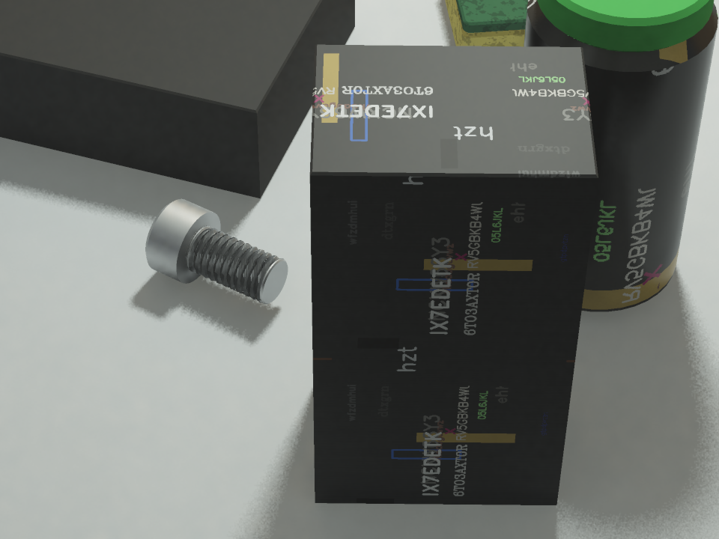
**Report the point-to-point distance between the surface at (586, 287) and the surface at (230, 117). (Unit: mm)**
162

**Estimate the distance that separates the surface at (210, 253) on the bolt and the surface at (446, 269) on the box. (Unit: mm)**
169

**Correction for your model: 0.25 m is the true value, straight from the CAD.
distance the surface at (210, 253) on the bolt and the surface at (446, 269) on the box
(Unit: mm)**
250

